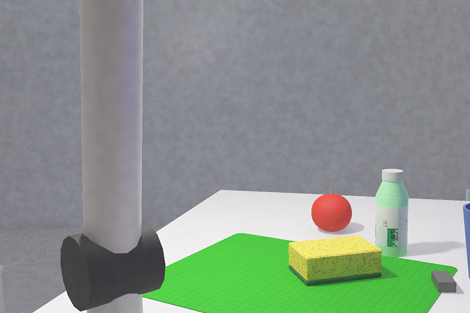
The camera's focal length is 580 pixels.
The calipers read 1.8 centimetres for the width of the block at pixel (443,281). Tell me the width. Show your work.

Actual span = 1.8 cm (given)
So the width is 1.8 cm.
